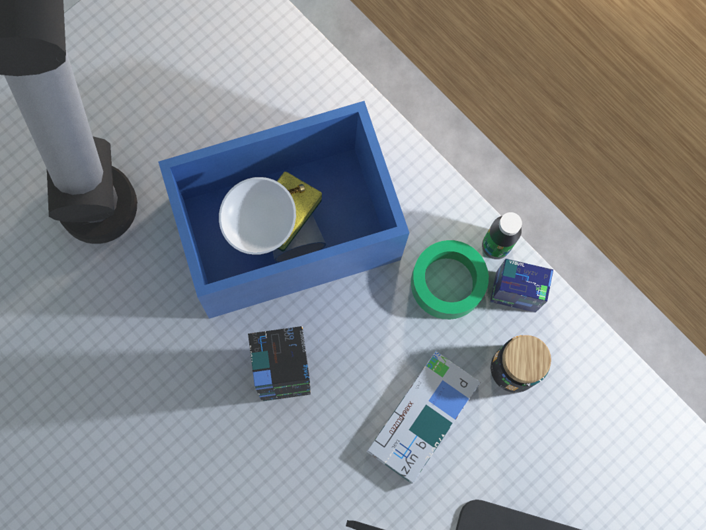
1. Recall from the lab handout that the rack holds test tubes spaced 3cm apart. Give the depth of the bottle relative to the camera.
Roughly 161cm.
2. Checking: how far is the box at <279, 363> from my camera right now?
Roughly 149cm.
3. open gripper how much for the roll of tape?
Roughly 11cm.
